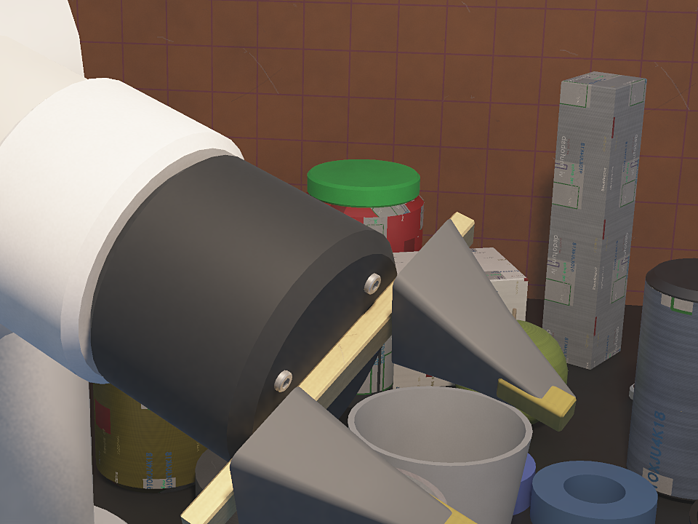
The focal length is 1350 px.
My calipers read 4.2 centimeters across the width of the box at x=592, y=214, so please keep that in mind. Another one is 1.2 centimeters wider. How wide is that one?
5.4 centimeters
